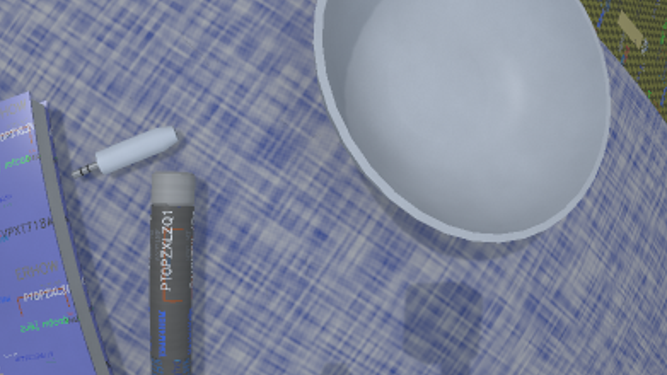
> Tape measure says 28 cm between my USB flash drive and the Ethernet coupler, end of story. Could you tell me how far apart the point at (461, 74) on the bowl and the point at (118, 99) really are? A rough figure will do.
Close to 16 cm.
